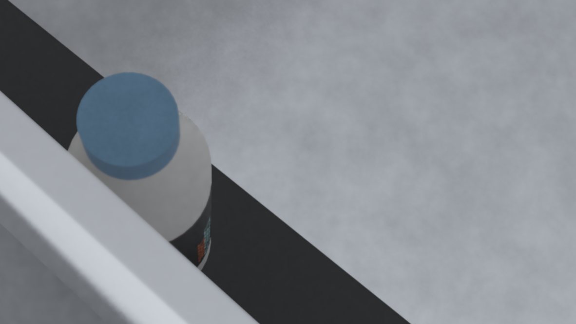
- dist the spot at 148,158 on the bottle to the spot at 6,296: 15.7cm.
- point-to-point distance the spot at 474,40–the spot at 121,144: 109.4cm.
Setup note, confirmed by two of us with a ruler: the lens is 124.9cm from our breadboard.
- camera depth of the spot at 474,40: 129.8cm.
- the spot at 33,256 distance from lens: 39.3cm.
